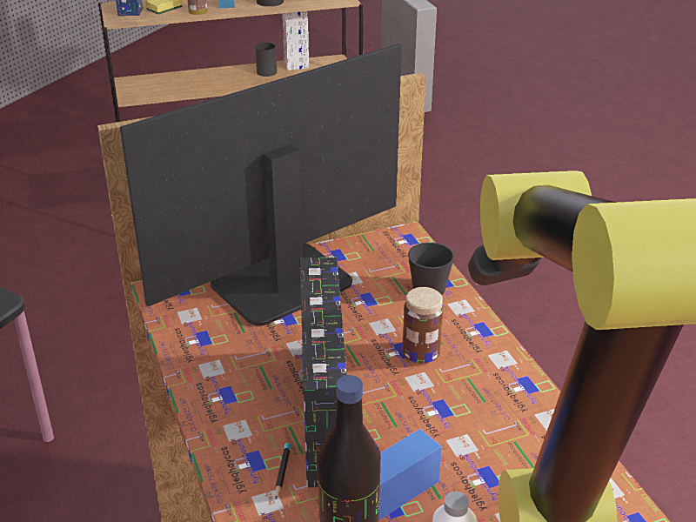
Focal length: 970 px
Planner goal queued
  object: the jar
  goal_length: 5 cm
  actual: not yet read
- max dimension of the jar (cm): 13
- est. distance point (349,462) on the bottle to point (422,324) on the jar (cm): 44
